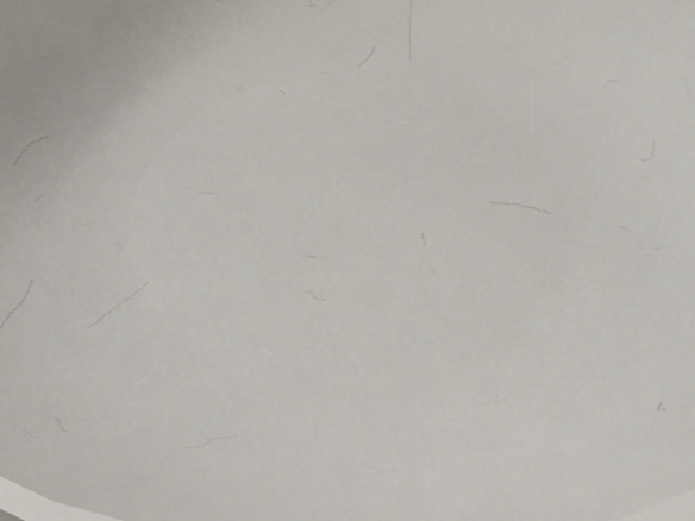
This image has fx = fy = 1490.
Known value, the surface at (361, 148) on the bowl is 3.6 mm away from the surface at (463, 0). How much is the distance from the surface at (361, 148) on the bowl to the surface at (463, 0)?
That 3.6 mm doesn't fit this picture. I'd estimate 3.6 cm.
